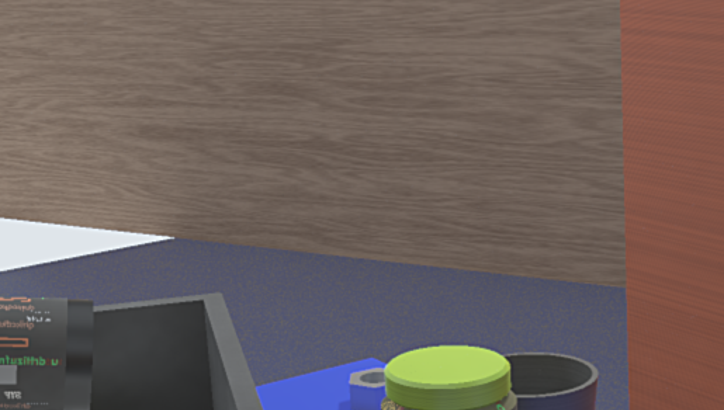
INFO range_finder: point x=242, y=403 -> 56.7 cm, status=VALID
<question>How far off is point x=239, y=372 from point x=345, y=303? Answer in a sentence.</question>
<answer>It comes to 287.3 cm.</answer>
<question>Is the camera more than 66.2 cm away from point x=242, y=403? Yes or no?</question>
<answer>No</answer>
